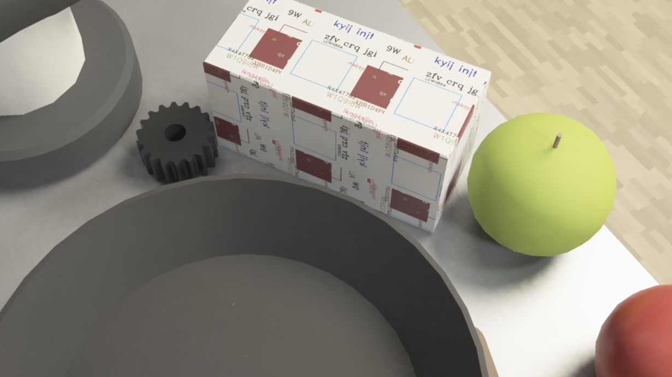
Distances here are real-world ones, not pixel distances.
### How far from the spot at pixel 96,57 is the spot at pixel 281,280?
Roughly 0.178 m in a straight line.

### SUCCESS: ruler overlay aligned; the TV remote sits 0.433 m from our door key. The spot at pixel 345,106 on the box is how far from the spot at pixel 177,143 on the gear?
It's about 0.112 m.

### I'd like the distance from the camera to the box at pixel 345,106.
0.433 m, roughly.

